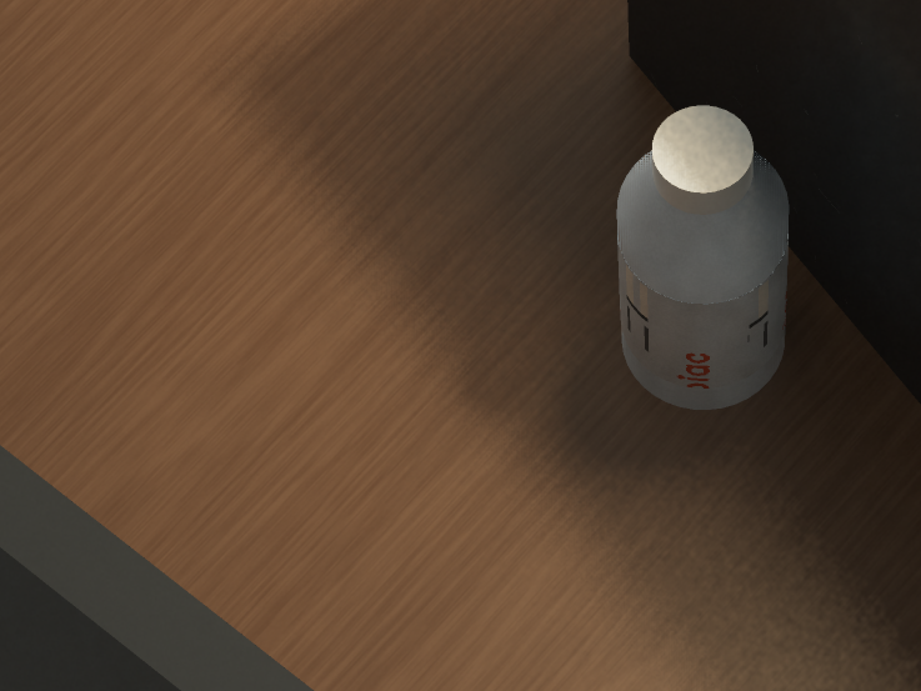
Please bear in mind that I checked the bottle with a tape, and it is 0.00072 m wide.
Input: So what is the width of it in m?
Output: Roughly 0.05 m. The 0.00072 m figure must have the wrong number or unit.
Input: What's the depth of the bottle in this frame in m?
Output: ~1.31 m
